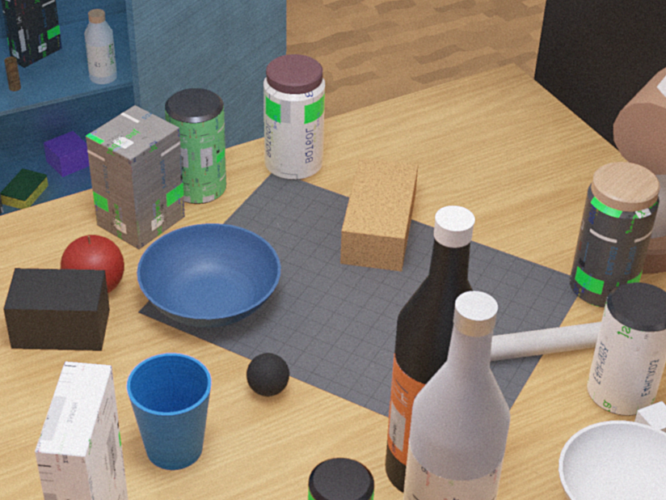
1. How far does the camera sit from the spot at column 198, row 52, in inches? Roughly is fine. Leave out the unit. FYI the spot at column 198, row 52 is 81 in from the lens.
81
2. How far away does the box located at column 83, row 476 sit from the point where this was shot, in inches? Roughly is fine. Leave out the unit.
35
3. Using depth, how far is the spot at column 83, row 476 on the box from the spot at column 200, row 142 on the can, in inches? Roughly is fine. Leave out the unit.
19
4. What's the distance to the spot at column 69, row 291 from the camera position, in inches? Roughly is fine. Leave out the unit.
46
